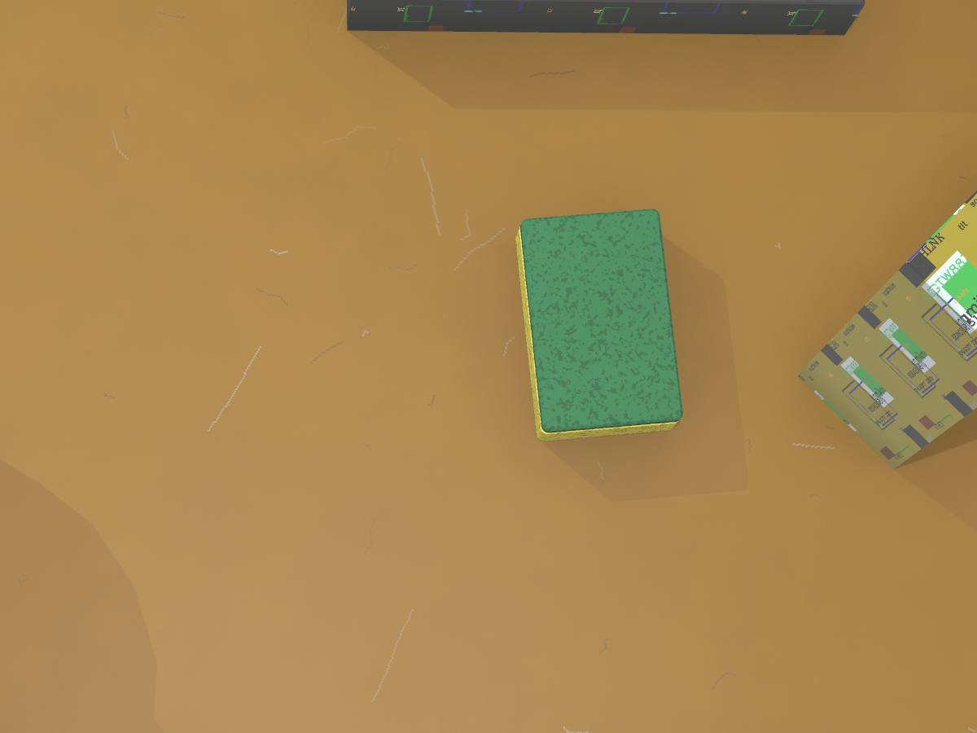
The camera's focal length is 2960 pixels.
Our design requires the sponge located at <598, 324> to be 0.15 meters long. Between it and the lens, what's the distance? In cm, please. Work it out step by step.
Physical span ≈ 9.3 cm
Opposite edges: (587, 214), (610, 435)
Span in pixels = √((610 − 587)² + (435 − 214)²) = 222 px
Depth = focal length × physical span ÷ span in pixels = 2960 × 9.3 ÷ 222 = 124.0 cm
